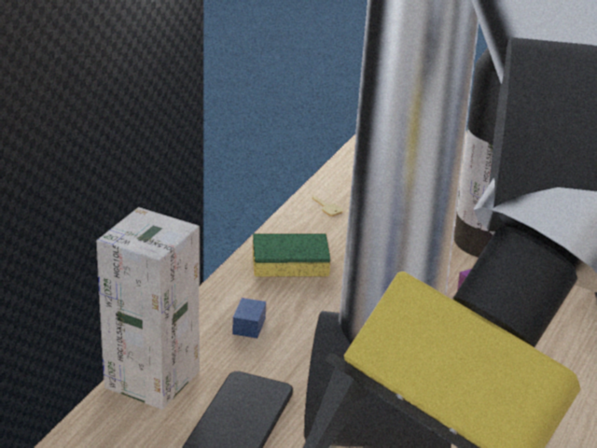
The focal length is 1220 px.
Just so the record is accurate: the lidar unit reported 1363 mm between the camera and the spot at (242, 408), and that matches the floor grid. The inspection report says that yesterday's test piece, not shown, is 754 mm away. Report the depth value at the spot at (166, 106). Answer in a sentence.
That's 2108 mm.
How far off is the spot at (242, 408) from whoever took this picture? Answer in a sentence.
It's 1363 mm away.
